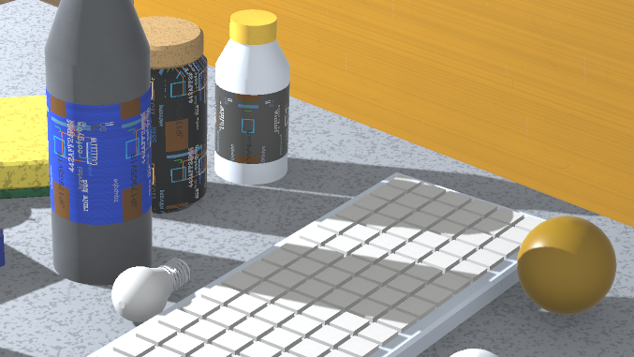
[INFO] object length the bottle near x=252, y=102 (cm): 11
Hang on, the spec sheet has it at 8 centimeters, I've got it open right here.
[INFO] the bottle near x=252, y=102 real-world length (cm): 8
